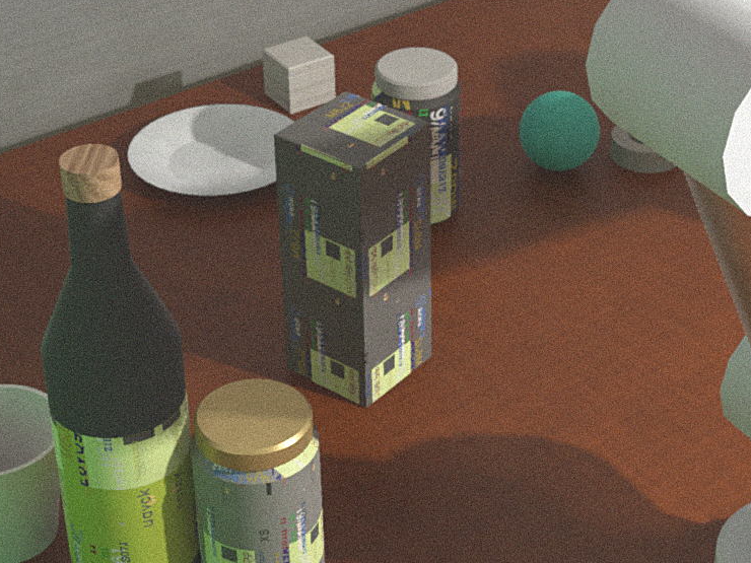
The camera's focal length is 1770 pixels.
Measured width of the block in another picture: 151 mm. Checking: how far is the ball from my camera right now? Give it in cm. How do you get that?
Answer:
Physical size ≈ 6.3 cm
Edges: (520, 131), (599, 131)
Apparent size = 599 − 520 = 79 px
Distance = focal length × physical size ÷ apparent size = 1770 × 6.3 ÷ 79 = 141.2 cm
